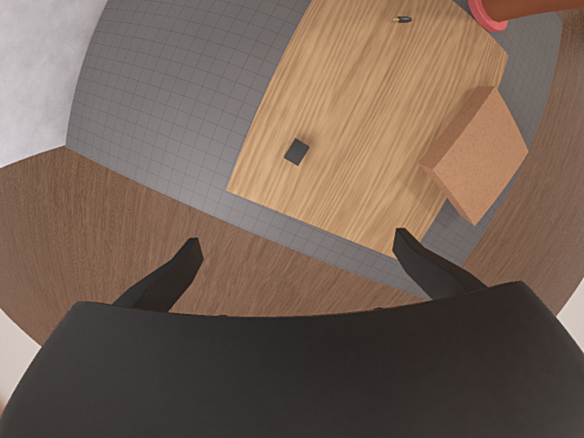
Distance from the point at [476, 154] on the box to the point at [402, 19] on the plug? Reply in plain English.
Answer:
About 0.234 m apart.
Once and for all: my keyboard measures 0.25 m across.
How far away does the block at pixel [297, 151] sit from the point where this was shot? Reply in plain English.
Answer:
I'd estimate 0.322 m.
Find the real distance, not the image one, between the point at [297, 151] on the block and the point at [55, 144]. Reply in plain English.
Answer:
0.49 m or so.
